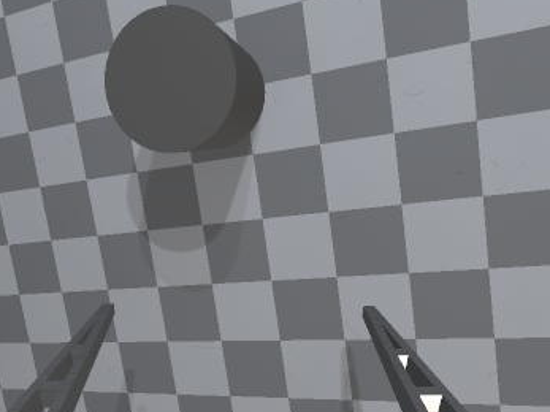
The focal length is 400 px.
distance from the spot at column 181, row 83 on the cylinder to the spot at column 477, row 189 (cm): 12
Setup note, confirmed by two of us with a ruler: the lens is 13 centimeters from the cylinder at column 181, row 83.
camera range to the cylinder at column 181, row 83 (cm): 13
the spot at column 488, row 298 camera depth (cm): 18
